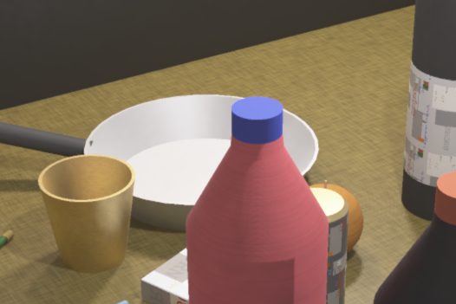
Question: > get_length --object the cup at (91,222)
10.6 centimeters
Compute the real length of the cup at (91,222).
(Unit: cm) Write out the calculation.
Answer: Real span: about 10.6 cm (from the question)
Answer: 10.6 cm
